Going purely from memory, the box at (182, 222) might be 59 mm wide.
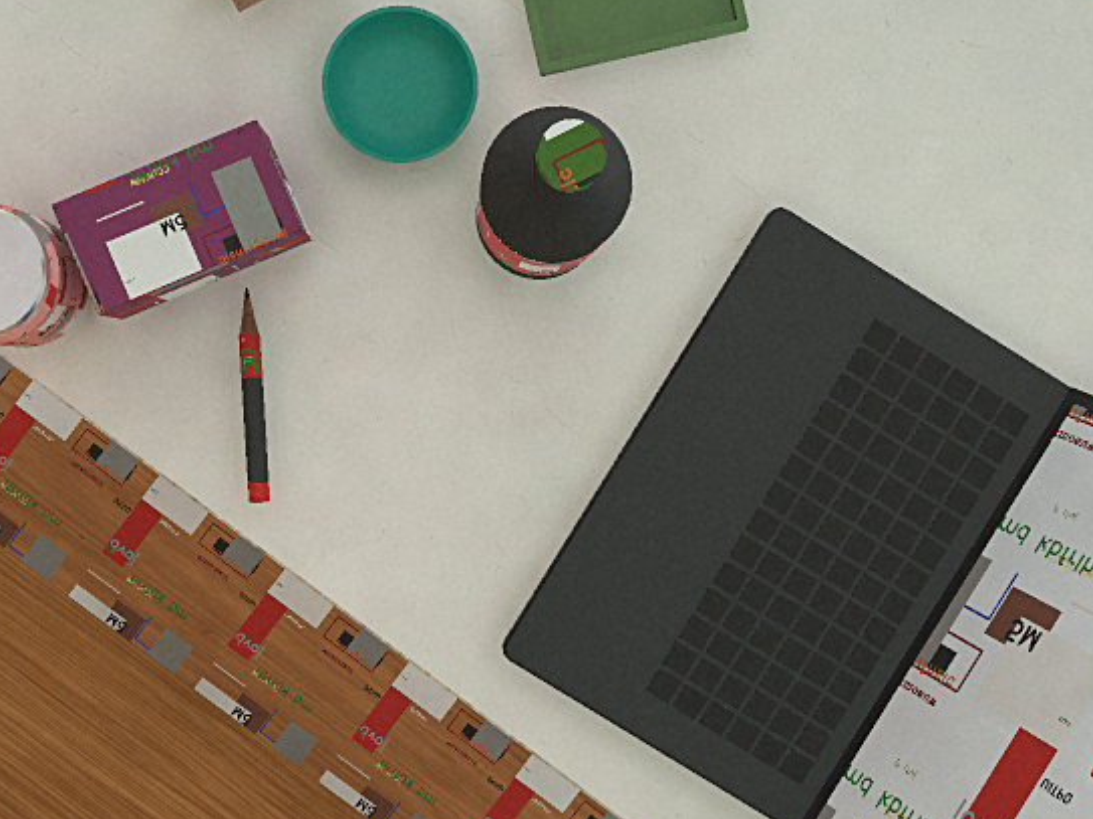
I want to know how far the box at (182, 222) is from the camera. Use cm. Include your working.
True size ≈ 7.2 cm
Opposite edges: (157, 162), (207, 283)
Size in pixels = √((207 - 157)² + (283 - 162)²) = 131 px
Focal length ≈ 1820 px
Depth = focal length × true size / size in pixels = 1820 × 7.2 / 131 = 100.0 cm
